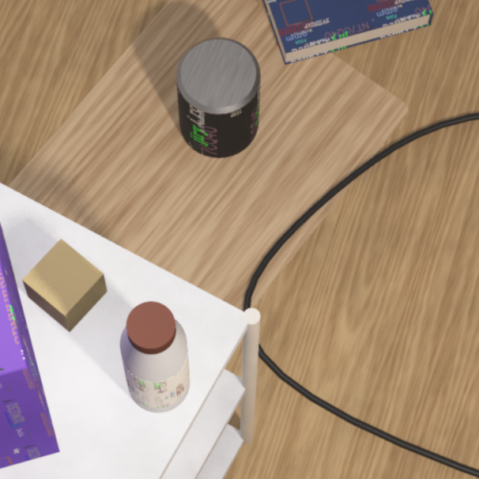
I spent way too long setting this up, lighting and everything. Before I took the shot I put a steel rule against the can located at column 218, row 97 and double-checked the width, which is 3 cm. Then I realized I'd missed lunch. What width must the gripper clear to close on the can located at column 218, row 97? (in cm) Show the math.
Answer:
Actual span = 3.0 cm (your figure)
There's nothing to calculate: the width is 3.0 cm.
